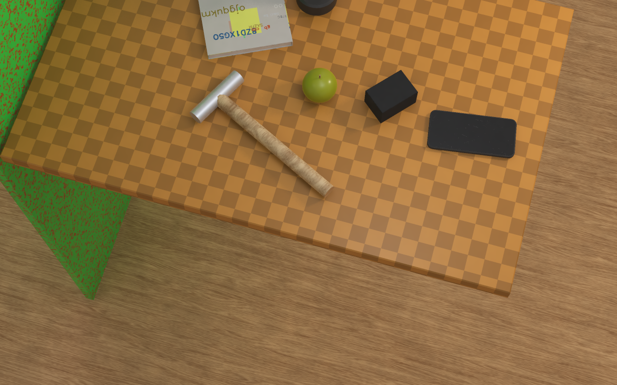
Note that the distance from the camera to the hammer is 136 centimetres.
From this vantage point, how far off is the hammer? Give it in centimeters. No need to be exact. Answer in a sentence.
The hammer has a depth from the camera of 136 centimetres.
